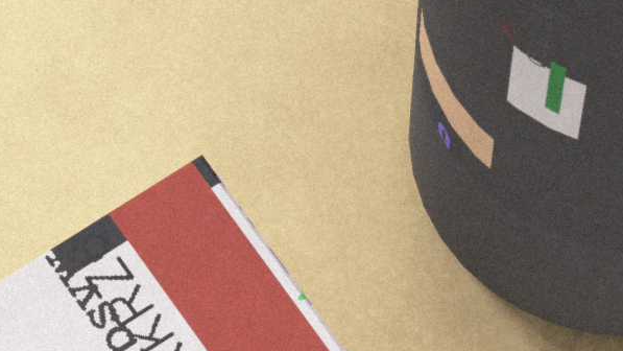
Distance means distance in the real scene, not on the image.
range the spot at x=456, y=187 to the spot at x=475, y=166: 1.8 cm
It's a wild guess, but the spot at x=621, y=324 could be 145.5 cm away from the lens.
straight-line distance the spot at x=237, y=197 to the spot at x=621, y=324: 7.2 cm
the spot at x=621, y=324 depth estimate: 80.6 cm
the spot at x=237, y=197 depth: 82 cm
